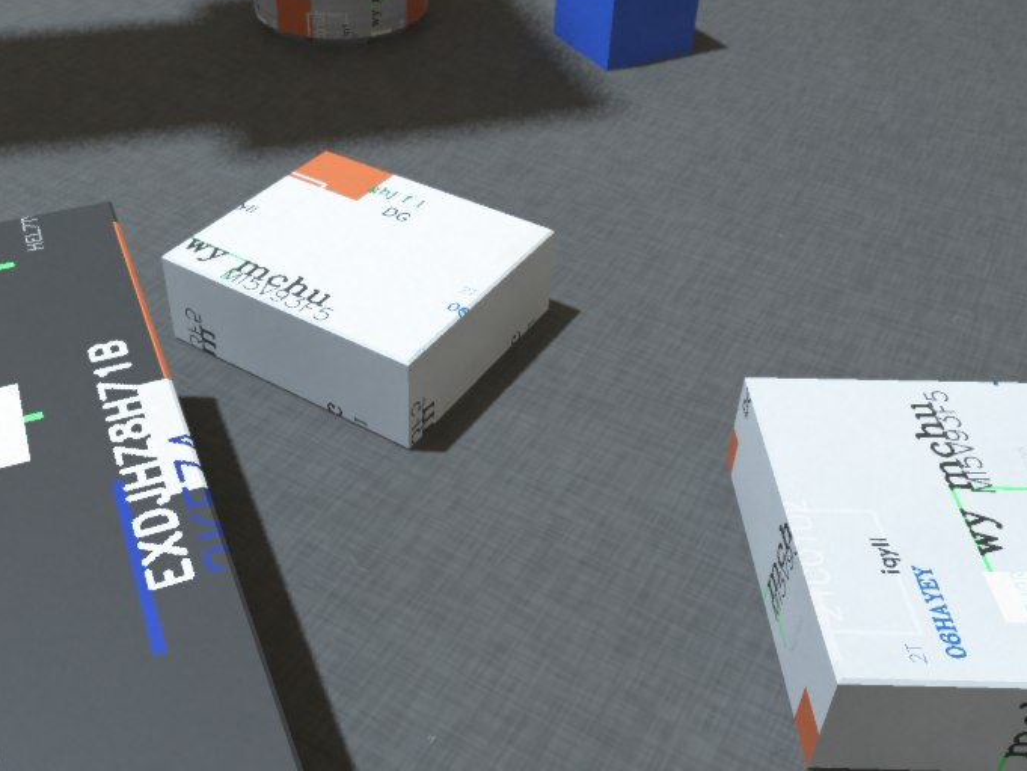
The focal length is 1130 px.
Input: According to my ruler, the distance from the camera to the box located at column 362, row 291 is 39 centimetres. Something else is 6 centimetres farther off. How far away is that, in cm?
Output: That would be 45 centimetres.
